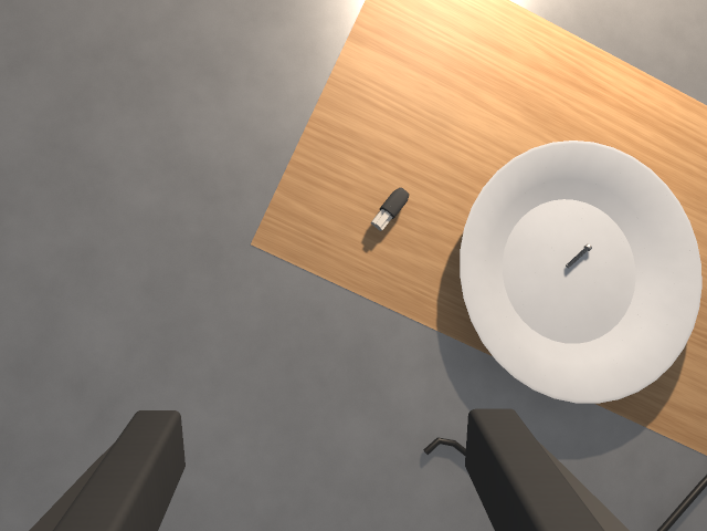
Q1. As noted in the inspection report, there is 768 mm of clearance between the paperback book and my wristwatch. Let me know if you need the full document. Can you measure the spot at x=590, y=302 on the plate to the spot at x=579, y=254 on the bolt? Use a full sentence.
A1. The segment joining the spot at x=590, y=302 on the plate and the spot at x=579, y=254 on the bolt has a length of 45 mm.

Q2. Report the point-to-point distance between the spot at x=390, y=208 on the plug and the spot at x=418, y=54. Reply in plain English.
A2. Straight-line distance, the spot at x=390, y=208 on the plug to the spot at x=418, y=54: 152 mm.

